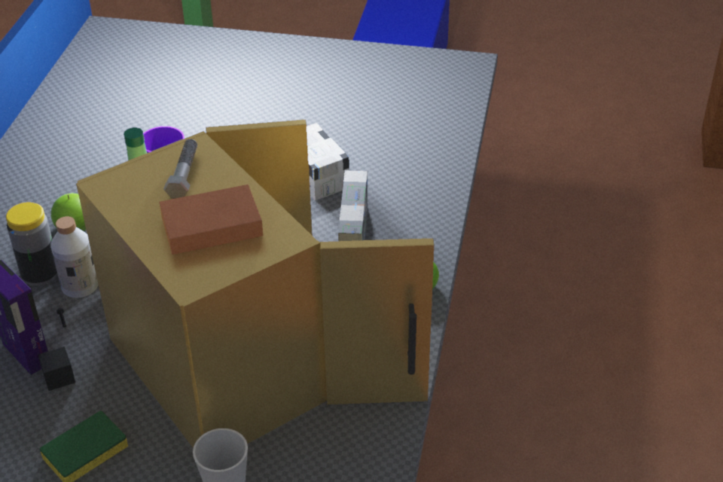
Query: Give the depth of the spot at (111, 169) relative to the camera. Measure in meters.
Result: Around 1.68 meters
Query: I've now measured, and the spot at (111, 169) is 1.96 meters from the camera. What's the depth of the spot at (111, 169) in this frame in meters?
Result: 1.96 meters
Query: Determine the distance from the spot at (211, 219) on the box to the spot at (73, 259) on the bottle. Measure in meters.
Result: Around 0.51 meters
